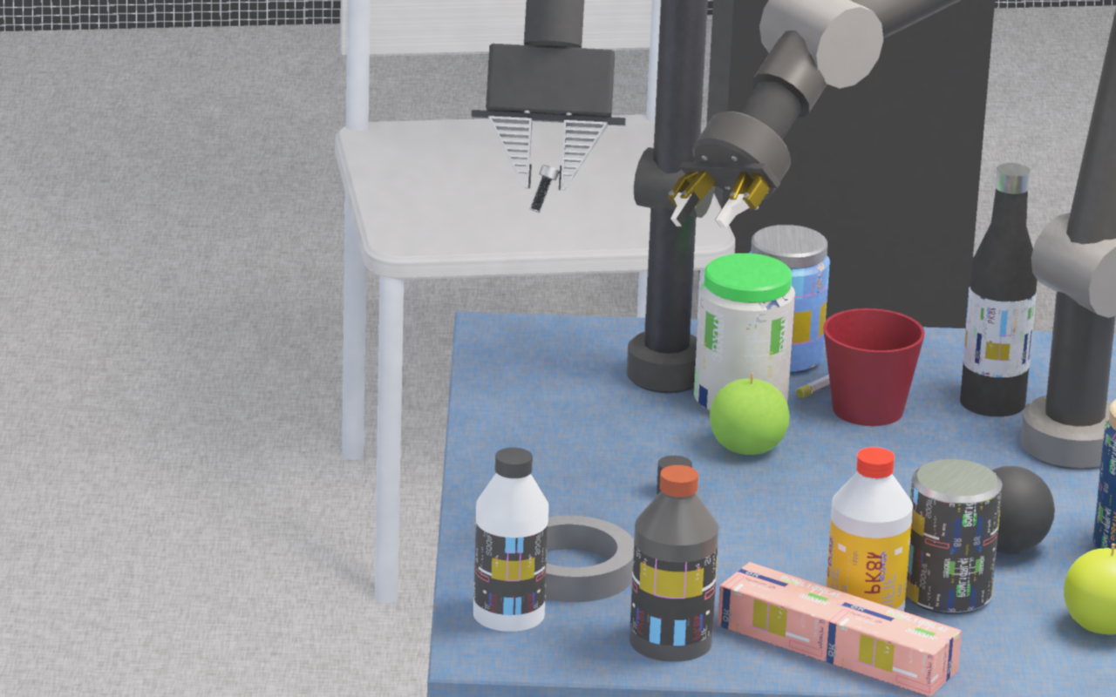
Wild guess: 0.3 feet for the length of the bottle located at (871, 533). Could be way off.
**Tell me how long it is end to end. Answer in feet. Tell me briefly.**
Roughly 0.4 feet at its longest.

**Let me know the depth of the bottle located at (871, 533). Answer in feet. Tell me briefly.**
10.7 feet, roughly.

